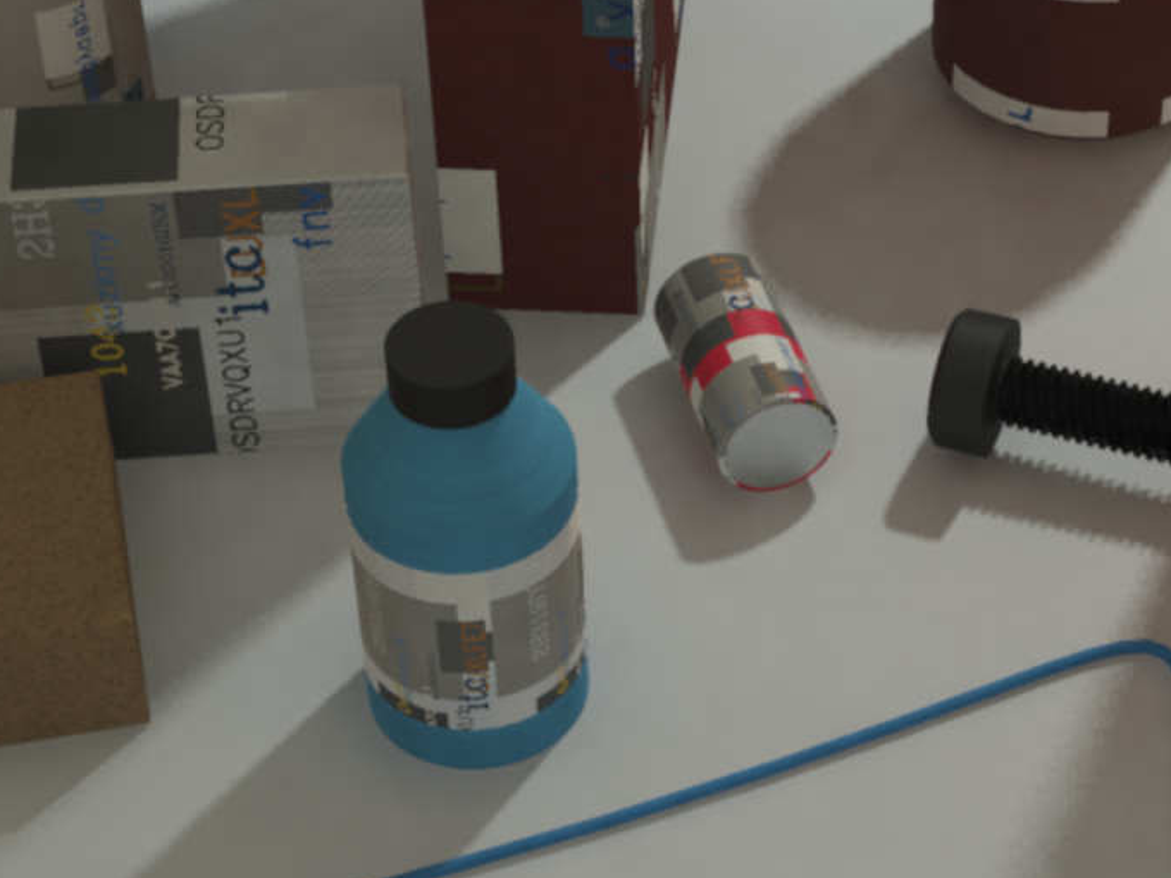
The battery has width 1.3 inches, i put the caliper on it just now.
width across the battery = 1.3 inches.
